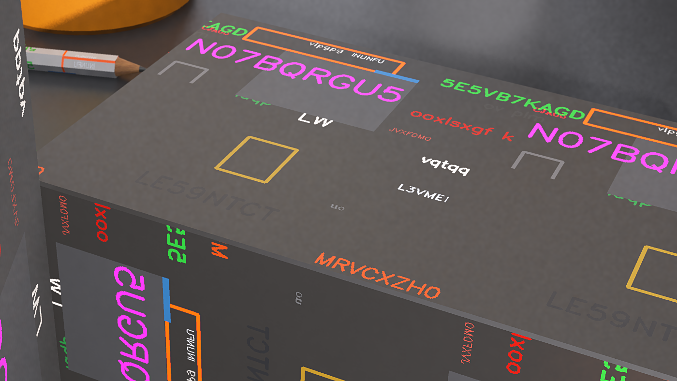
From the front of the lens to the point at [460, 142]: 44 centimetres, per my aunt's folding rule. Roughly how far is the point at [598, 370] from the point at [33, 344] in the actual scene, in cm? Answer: 18
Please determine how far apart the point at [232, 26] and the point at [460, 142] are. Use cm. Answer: 12
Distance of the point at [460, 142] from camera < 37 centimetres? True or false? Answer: False
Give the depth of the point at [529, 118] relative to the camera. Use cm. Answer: 46
